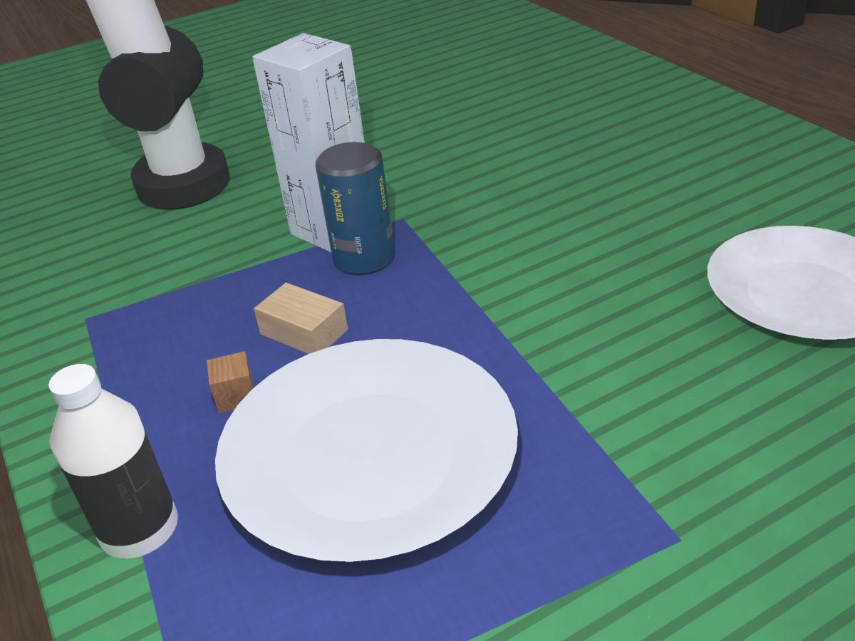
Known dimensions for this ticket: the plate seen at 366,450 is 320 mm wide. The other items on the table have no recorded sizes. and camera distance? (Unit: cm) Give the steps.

True size ≈ 32.0 cm, as given
Endpoints: (218, 486), (513, 413)
Size in the image = √((513 - 218)² + (486 - 413)²) = 304 px
Focal length ≈ 890 px
Distance from the camera = focal length · true size / size in the image = 890 · 32.0 / 304 = 93.7 cm
